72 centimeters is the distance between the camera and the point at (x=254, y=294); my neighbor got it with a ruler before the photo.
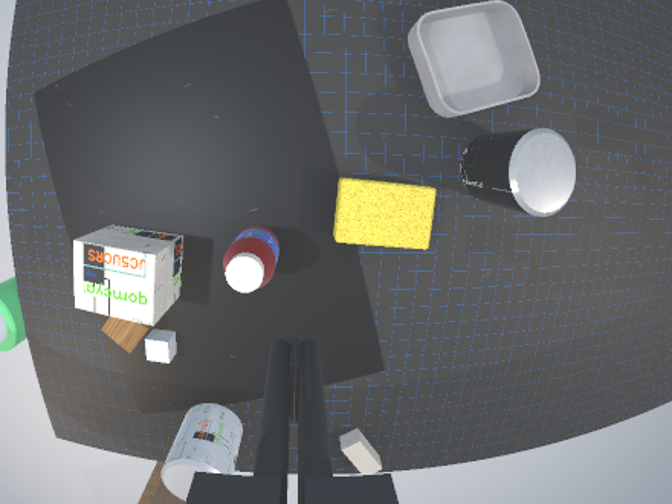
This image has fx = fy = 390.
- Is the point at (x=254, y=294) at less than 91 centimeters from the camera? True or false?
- true
